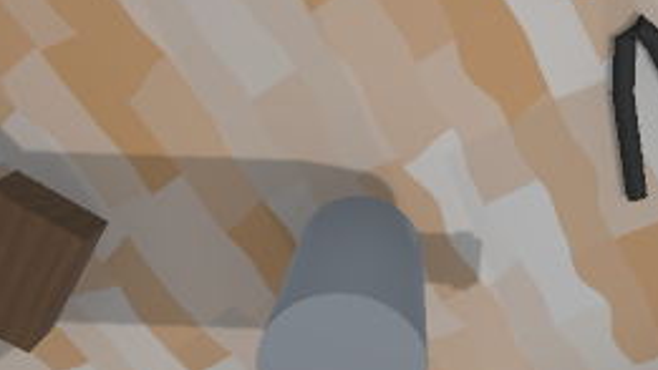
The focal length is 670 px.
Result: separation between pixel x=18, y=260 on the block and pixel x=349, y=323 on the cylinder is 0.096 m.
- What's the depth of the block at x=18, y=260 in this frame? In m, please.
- Approximately 0.176 m.
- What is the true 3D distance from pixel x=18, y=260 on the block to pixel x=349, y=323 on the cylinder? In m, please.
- 0.096 m.
